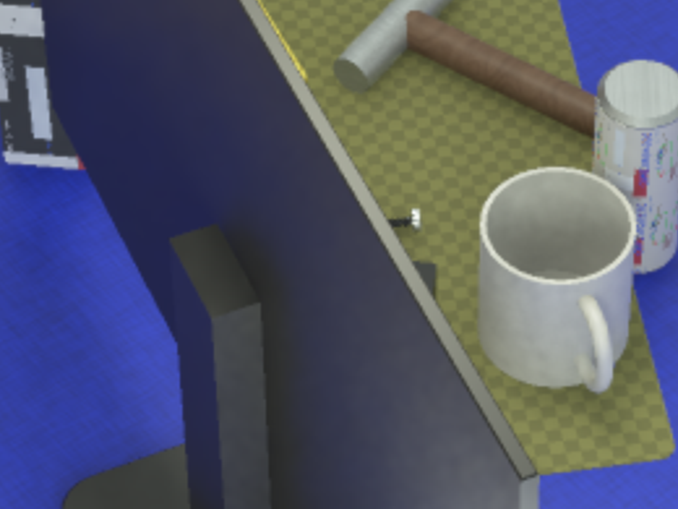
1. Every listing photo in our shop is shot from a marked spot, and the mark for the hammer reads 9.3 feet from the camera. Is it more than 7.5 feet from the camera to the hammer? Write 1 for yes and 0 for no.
1
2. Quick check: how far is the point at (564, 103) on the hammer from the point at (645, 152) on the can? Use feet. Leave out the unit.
0.7
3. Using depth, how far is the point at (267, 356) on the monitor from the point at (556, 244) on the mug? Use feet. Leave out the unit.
1.6
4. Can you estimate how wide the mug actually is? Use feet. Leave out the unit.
0.4
